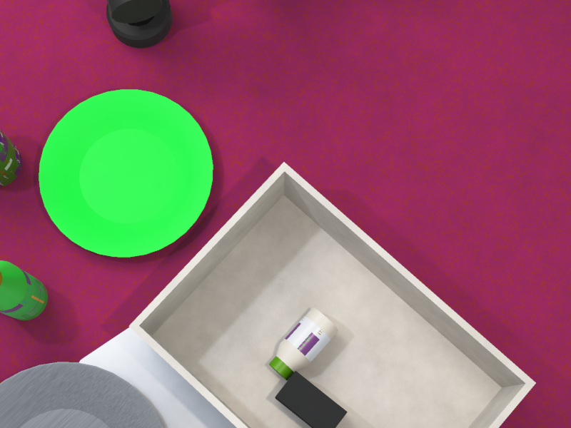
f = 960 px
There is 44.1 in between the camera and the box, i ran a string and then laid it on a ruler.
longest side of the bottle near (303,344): 3.4 in
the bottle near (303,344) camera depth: 45.2 in
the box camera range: 44.1 in
